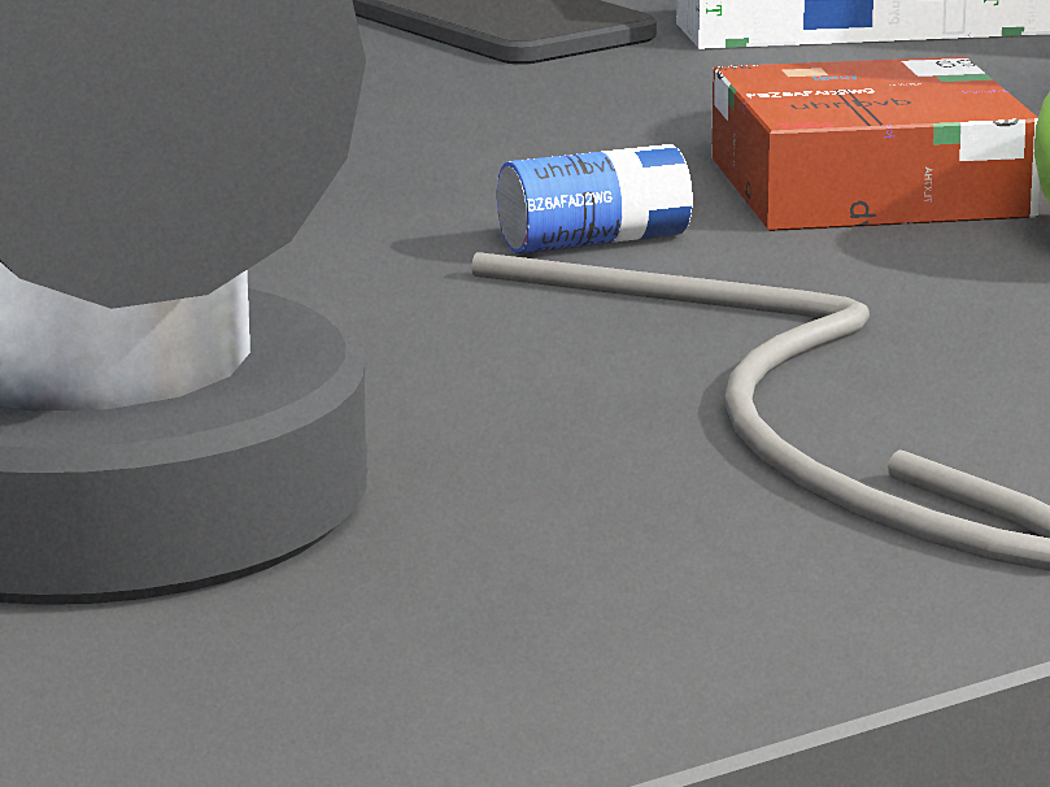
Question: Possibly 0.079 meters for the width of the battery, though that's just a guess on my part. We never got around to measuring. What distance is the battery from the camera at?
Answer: about 0.883 meters

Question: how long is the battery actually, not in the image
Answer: about 0.055 meters

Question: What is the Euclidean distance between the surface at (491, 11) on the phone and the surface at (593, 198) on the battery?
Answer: about 0.271 meters

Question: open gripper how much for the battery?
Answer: about 0.026 meters

